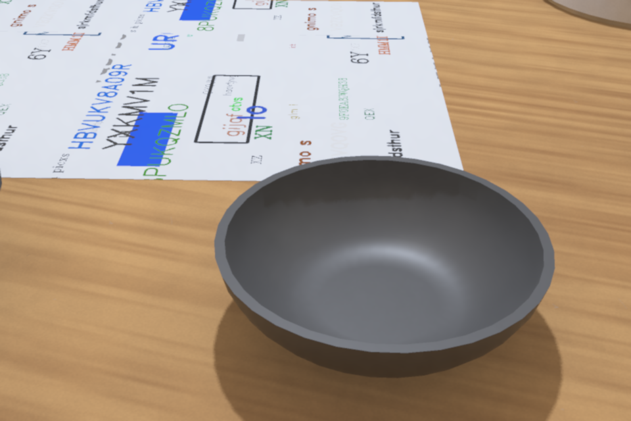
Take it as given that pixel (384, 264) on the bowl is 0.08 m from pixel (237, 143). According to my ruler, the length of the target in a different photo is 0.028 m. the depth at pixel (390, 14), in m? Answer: 0.366
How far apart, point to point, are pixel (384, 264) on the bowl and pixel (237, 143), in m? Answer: 0.08
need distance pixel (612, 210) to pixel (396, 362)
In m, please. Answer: 0.108
